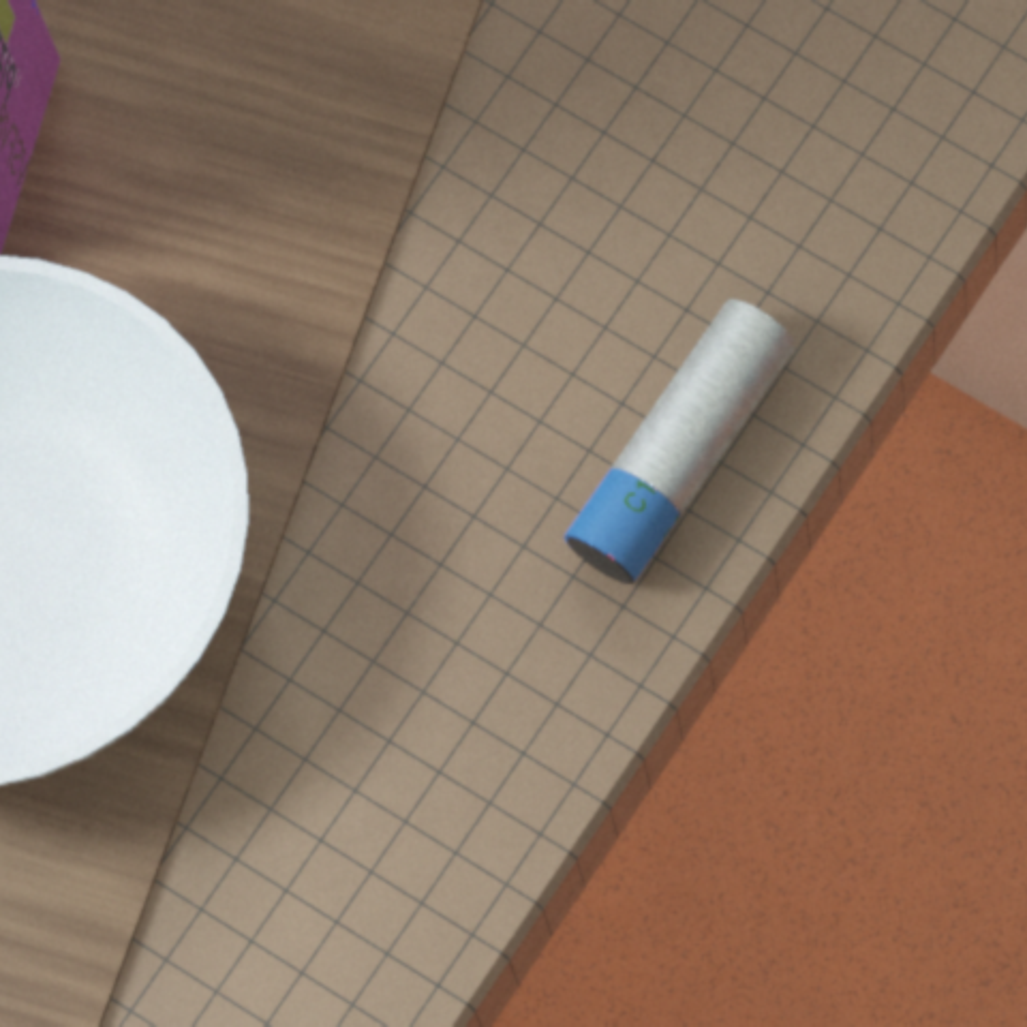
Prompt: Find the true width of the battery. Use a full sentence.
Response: In reality, the battery is 1.8 centimeters wide.

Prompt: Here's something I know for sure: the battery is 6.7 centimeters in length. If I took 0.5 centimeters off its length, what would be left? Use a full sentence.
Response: Going by the figure you gave, it's 6.2 centimeters.

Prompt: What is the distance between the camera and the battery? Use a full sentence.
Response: The distance between the lens and the battery is 106.1 centimeters.

